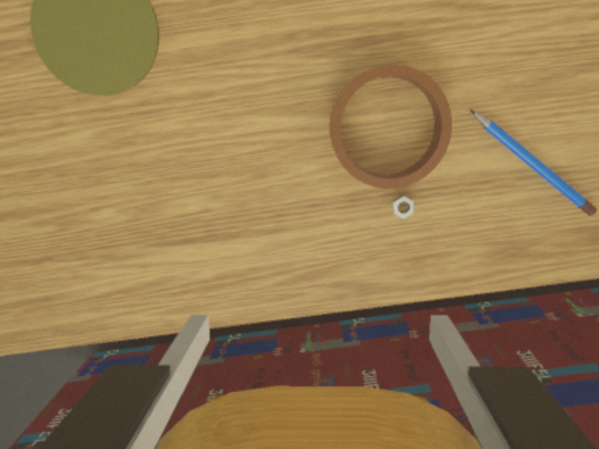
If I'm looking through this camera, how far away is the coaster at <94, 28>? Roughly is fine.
~37 centimeters
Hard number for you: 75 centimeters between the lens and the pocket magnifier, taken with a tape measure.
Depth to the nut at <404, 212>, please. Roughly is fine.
~40 centimeters
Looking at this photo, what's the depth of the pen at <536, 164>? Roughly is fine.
~38 centimeters
